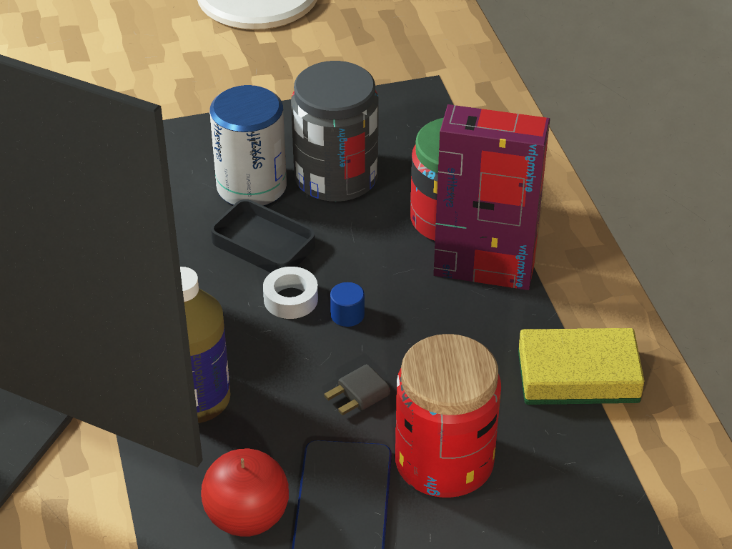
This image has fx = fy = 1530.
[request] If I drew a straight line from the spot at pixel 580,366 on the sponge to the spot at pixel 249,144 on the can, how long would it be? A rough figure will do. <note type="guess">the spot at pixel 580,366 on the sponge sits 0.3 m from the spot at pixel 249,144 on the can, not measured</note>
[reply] 0.4 m
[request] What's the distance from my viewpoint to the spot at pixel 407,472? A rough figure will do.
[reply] 1.3 m
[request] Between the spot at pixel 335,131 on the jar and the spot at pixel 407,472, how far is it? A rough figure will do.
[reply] 0.4 m
